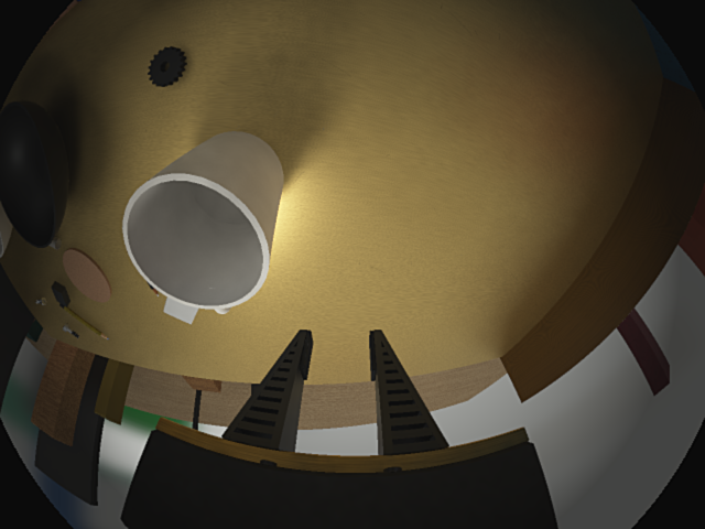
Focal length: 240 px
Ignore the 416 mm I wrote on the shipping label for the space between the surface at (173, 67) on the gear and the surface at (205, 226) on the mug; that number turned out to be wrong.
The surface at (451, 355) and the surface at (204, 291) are 498 mm apart.
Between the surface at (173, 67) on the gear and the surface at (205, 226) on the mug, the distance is 129 mm.
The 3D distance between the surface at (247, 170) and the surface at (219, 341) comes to 288 mm.
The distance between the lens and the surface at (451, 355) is 471 mm.
